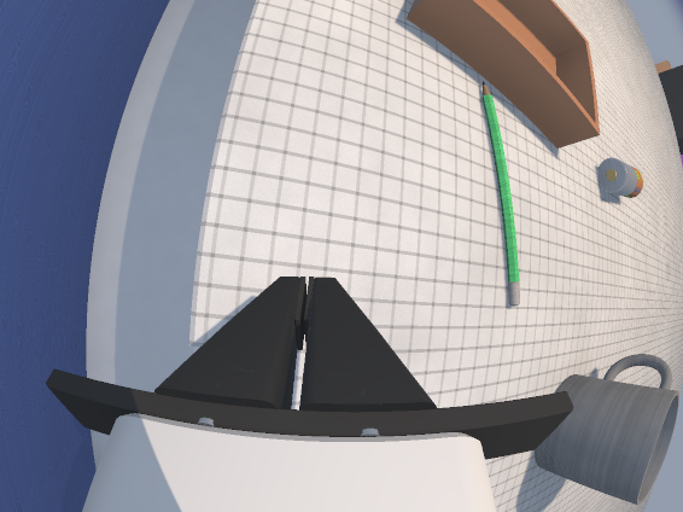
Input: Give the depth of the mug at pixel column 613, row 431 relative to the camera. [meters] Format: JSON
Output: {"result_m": 0.145}
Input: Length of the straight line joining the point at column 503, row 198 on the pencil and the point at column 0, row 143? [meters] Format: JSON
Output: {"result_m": 0.608}
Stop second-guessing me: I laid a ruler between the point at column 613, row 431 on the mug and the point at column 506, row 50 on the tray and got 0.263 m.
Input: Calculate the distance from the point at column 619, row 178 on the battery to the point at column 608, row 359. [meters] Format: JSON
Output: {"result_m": 0.185}
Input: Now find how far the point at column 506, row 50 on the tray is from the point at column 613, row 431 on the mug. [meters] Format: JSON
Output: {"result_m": 0.263}
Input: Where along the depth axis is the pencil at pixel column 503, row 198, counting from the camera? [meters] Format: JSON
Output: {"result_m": 0.192}
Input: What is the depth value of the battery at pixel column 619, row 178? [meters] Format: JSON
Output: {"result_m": 0.242}
